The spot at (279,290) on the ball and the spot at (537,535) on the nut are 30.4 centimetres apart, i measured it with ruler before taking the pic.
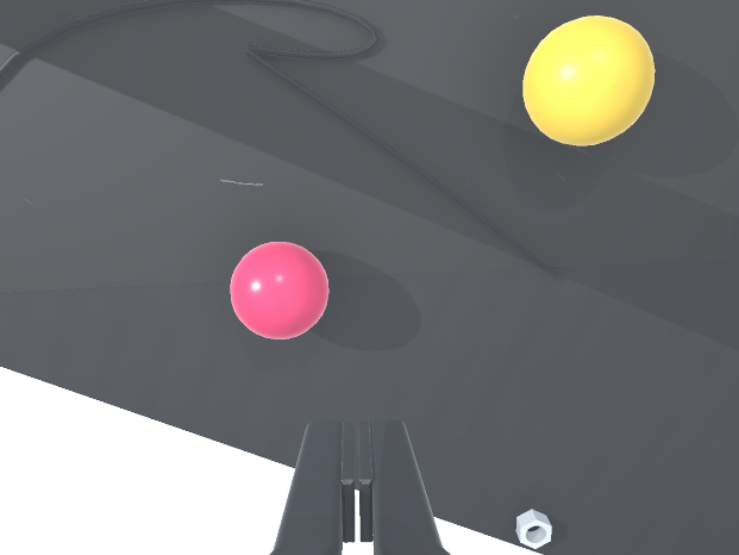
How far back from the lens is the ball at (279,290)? 34.3 centimetres from the camera.
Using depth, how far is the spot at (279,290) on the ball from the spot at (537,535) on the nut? 30.4 centimetres, going by the figure you gave.
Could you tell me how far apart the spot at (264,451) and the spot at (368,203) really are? It comes to 21 centimetres.
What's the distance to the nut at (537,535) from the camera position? The camera is 46.9 centimetres from the nut at (537,535).
